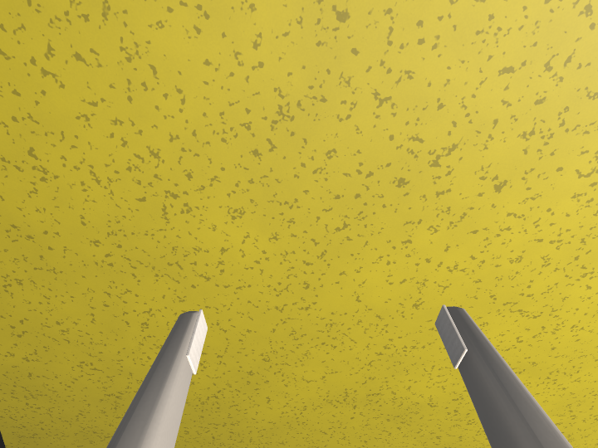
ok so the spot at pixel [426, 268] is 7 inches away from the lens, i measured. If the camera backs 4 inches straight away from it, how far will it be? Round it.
Going by the figure you gave, it's 11 inches.

